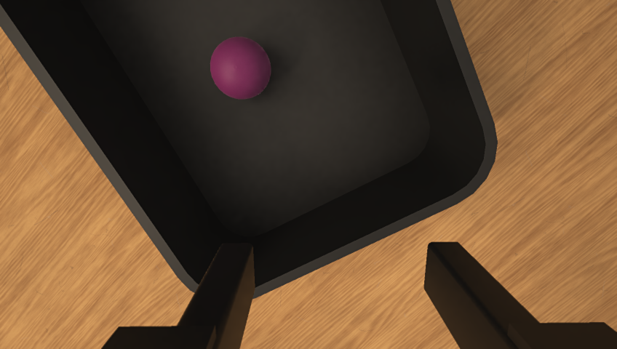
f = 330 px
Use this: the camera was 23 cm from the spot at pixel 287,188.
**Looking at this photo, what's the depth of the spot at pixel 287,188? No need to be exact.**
23 cm

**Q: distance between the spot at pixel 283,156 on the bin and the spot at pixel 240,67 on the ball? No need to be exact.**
7 cm

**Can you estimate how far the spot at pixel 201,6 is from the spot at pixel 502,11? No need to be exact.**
19 cm

